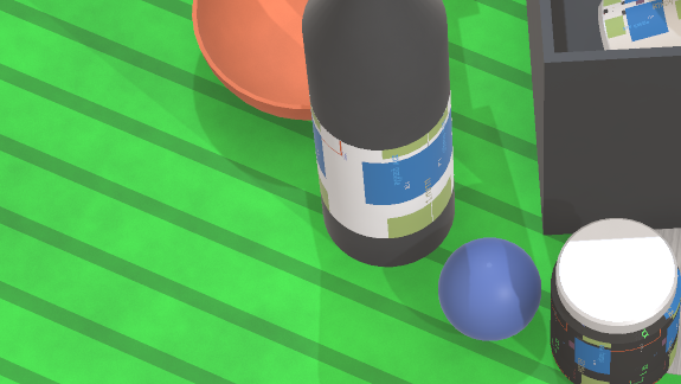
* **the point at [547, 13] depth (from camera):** 2 m
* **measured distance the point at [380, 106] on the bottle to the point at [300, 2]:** 0.29 m
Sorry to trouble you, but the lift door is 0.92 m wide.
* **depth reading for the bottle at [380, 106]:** 1.99 m
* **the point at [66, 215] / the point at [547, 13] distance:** 0.39 m
